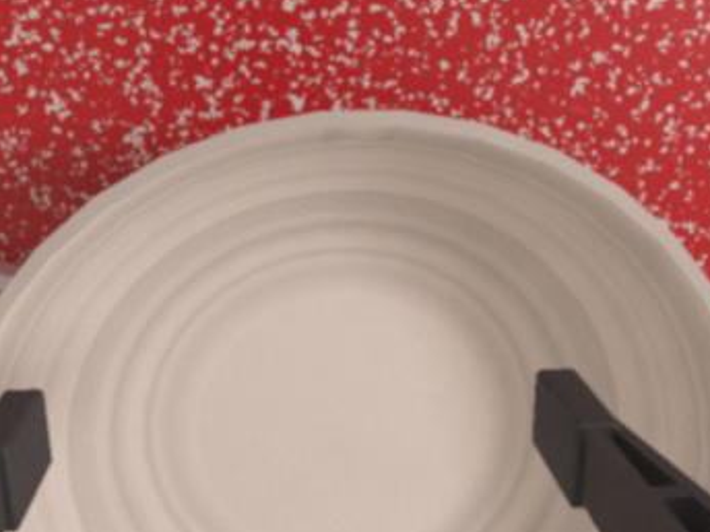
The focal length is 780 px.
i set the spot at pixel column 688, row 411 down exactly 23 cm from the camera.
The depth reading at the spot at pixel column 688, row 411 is 23 cm.
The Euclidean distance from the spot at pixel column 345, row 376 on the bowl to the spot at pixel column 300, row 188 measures 6.9 cm.
